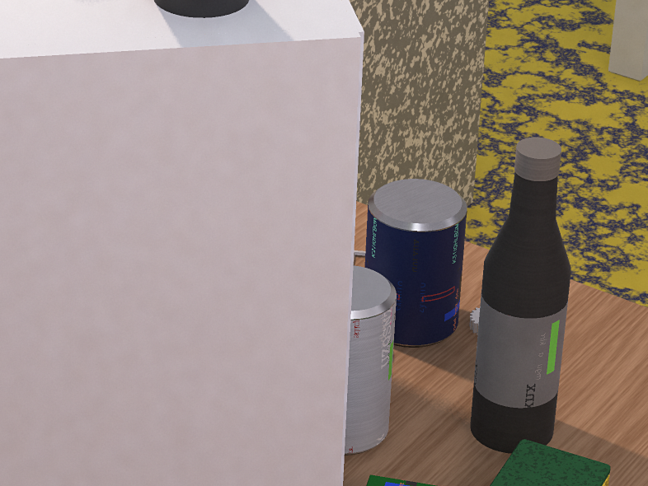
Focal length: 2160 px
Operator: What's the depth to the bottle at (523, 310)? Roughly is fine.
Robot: about 1.5 m
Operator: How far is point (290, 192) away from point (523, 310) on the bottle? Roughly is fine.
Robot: about 0.3 m
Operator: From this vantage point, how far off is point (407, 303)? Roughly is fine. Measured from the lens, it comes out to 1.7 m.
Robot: 1.7 m
